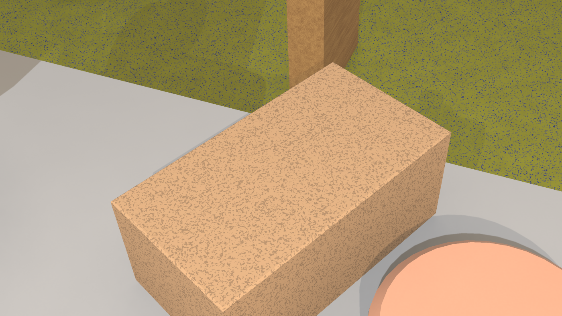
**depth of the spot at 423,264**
Roughly 0.248 m.

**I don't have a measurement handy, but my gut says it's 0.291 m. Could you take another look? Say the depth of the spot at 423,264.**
Roughly 0.248 m.

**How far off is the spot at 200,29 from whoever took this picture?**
Roughly 1.914 m.

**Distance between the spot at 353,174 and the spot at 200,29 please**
Roughly 1.715 m.

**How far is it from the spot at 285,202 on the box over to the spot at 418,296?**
Roughly 0.057 m.

